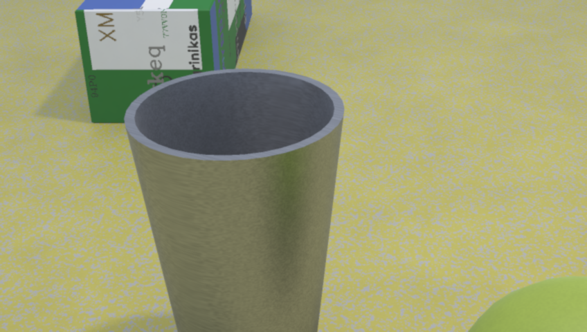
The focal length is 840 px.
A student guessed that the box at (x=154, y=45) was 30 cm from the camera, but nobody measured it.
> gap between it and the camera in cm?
44.4
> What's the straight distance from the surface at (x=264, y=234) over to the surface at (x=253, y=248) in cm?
0.6
